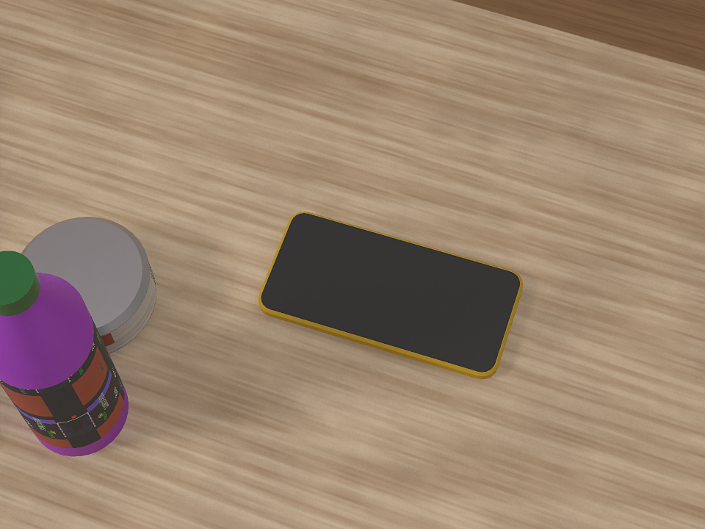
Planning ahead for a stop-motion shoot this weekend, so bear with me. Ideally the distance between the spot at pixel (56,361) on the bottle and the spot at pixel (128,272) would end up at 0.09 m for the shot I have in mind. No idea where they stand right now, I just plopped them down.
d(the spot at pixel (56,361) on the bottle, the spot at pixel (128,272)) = 0.14 m
